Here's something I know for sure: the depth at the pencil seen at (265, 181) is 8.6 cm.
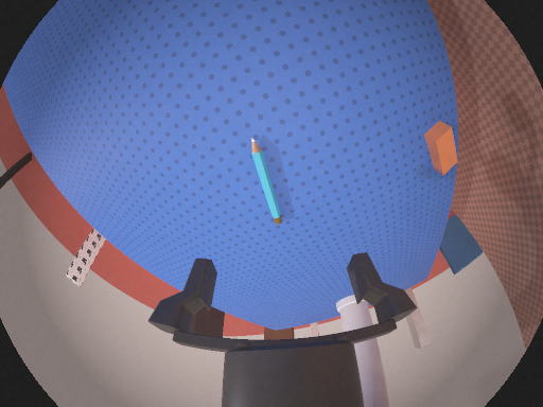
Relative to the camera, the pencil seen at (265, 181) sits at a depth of 8.6 cm.
